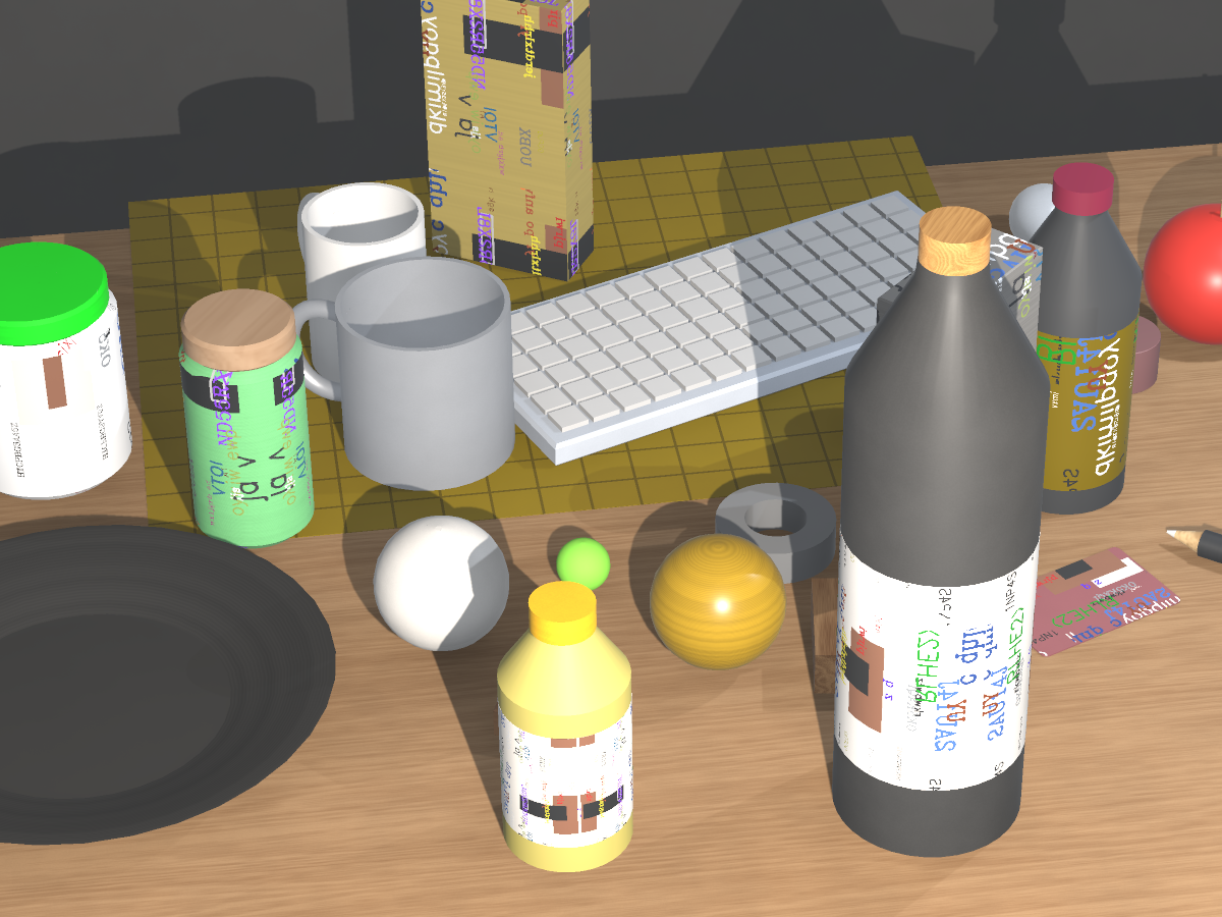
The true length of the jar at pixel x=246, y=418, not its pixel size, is 0.13 metres.
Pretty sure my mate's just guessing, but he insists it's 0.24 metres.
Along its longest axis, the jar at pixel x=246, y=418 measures 0.13 metres.
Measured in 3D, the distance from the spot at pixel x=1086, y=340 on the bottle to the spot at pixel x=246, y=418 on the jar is 0.42 metres.
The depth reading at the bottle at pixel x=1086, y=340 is 1.76 metres.
